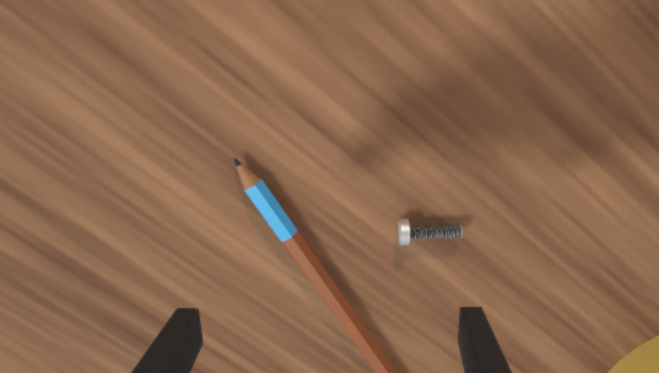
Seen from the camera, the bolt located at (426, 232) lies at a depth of 18.3 cm.
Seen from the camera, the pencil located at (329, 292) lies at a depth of 19.5 cm.
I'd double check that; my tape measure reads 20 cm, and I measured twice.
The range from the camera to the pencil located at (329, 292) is 20 cm.
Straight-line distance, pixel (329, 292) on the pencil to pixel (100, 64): 11.5 cm.
